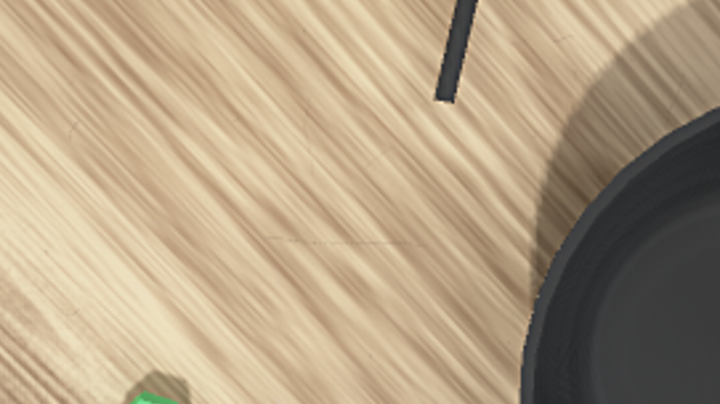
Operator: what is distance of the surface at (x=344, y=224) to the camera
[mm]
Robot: 253
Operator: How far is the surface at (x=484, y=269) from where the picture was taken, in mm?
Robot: 259
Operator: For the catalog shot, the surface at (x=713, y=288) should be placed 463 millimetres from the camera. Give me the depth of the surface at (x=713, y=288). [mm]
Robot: 264
